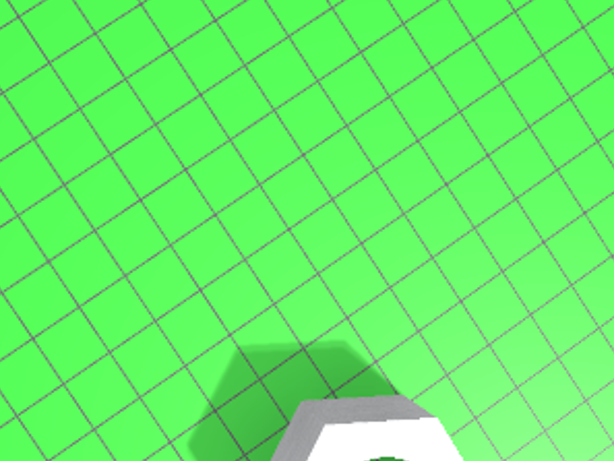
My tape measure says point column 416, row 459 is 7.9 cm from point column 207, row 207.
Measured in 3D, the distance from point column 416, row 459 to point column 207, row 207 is 7.9 cm.
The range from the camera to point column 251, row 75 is 26.1 cm.
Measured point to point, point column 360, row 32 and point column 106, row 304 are 9.7 cm apart.
